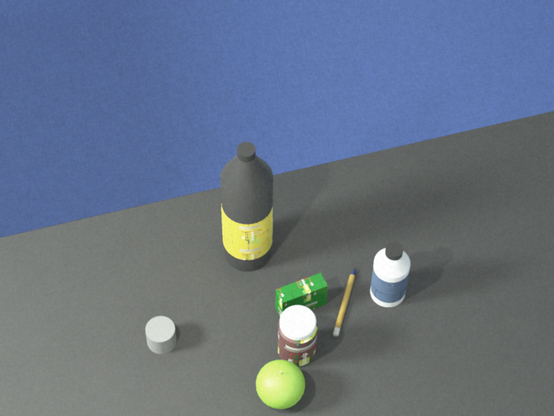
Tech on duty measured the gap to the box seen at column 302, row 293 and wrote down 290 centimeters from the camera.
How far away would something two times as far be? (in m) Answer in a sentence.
That would be 5.8 m.
